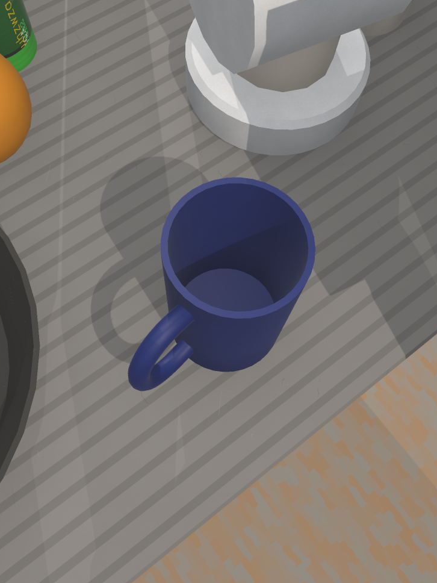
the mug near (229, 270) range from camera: 0.334 meters
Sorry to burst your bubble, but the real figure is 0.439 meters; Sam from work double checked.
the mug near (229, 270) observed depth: 0.439 meters
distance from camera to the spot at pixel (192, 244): 0.374 meters
